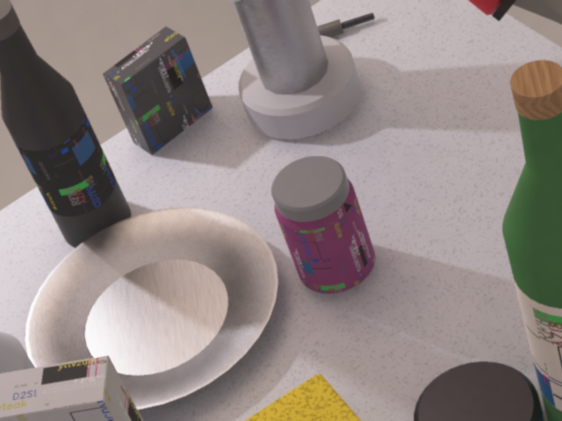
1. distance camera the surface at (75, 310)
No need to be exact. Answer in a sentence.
In camera coordinates, the surface at (75, 310) has a depth of 127 centimetres.
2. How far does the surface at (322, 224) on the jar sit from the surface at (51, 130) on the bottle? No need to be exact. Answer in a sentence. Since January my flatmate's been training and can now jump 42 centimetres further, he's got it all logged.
The segment joining the surface at (51, 130) on the bottle and the surface at (322, 224) on the jar has a length of 23 centimetres.
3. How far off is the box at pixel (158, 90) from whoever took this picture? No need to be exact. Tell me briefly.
The depth of the box at pixel (158, 90) is 136 centimetres.
